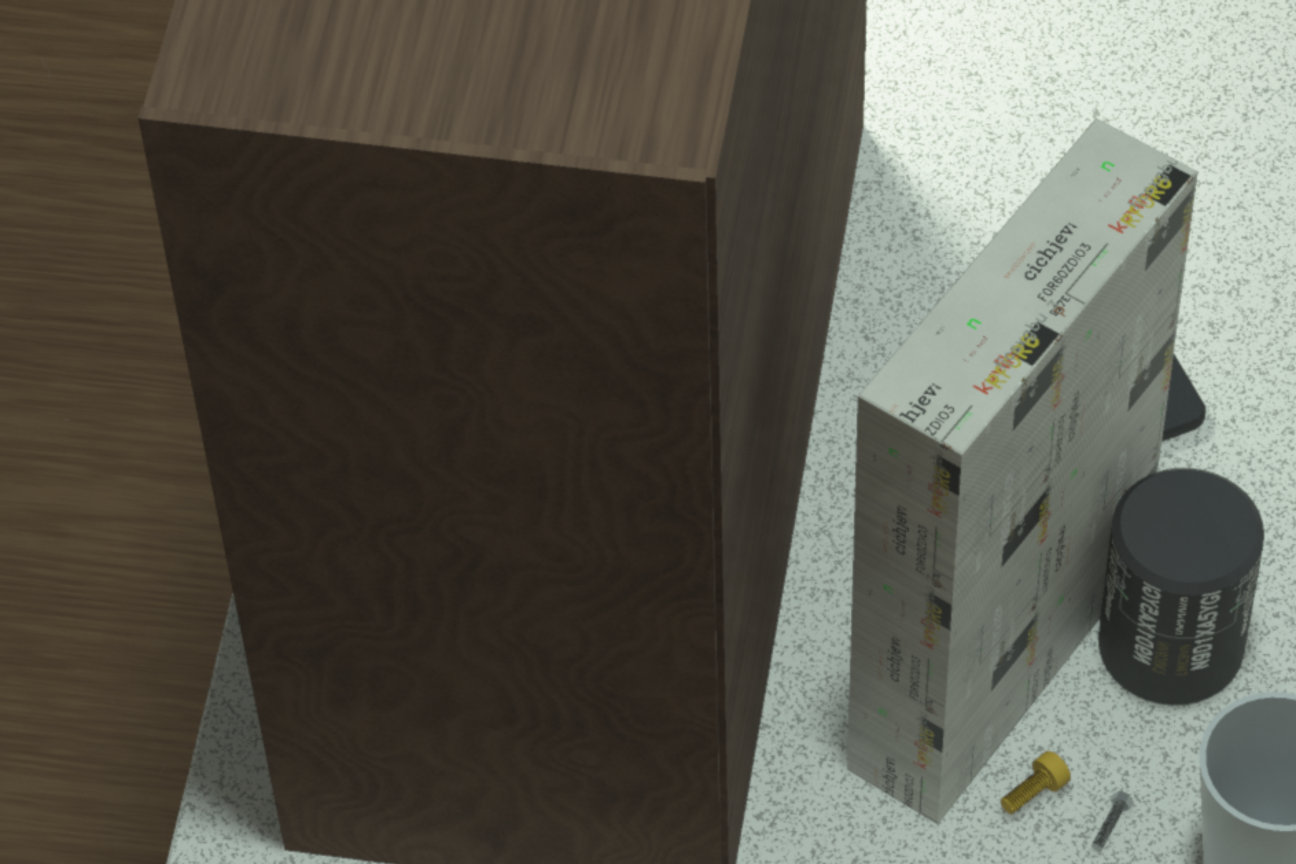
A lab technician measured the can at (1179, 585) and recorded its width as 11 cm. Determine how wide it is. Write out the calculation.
Physical size ≈ 11.0 cm, as given
Answer: 11.0 cm
